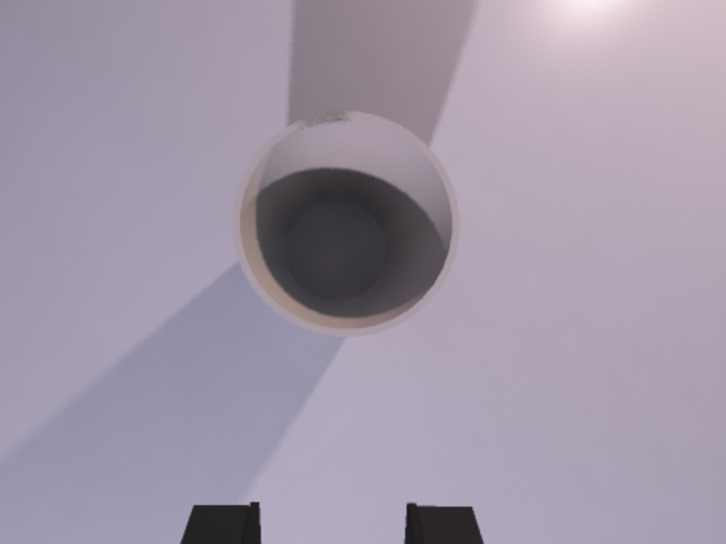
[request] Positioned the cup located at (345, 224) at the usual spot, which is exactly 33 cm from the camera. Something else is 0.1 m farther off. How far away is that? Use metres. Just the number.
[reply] 0.43
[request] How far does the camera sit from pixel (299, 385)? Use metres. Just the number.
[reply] 0.324
